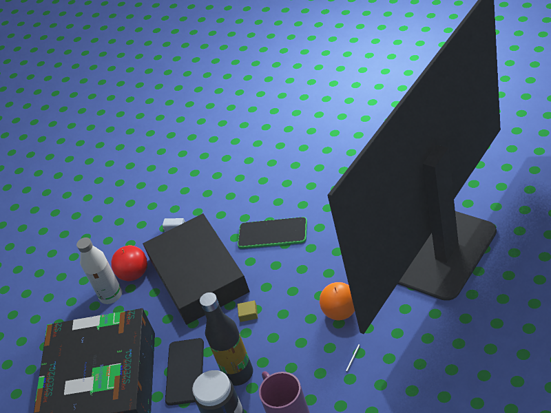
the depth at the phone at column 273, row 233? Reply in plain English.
The depth of the phone at column 273, row 233 is 2.08 m.
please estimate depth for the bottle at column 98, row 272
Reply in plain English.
Measured from the camera, the bottle at column 98, row 272 is 1.97 m away.
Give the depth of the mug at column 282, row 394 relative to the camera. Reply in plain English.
The mug at column 282, row 394 has a depth from the camera of 1.75 m.
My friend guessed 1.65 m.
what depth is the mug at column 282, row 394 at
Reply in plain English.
Along the camera's viewing axis, the mug at column 282, row 394 is 1.75 m out.
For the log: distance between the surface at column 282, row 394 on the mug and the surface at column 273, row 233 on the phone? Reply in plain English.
Measured point to point, the surface at column 282, row 394 on the mug and the surface at column 273, row 233 on the phone are 0.43 m apart.
